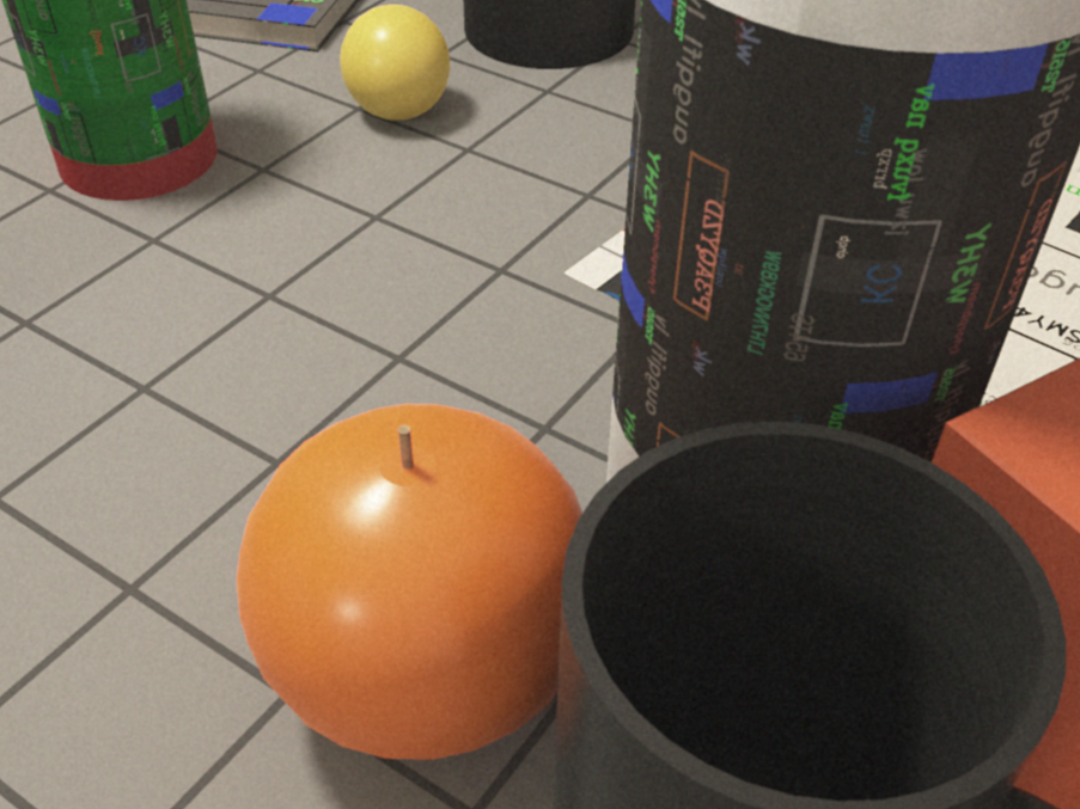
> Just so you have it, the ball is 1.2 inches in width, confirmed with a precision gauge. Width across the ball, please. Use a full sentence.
In reality, the ball is 1.2 inches wide.
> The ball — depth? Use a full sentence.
The camera sees the ball at a depth of 12.9 inches.
